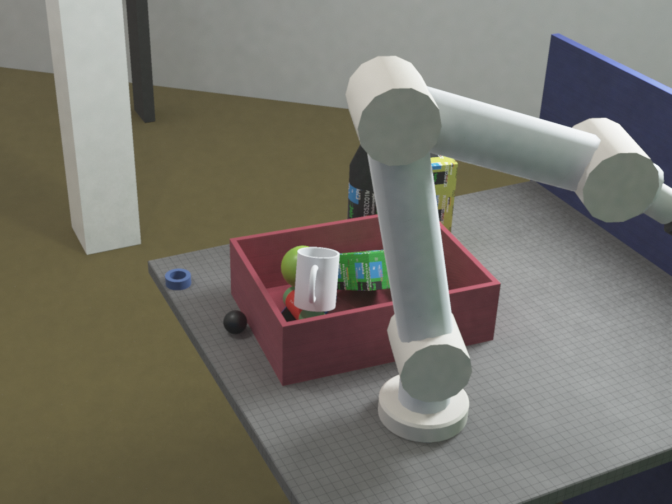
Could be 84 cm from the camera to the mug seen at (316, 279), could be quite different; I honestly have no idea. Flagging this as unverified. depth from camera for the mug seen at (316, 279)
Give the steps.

True size ≈ 7.0 cm
Opposite edges: (295, 277), (336, 280)
Apparent size = √((336 - 295)² + (280 - 277)²) = 41 px
Focal length ≈ 1000 px
Depth = focal length · true size / apparent size = 1000 · 7.0 / 41 = 170.7 cm
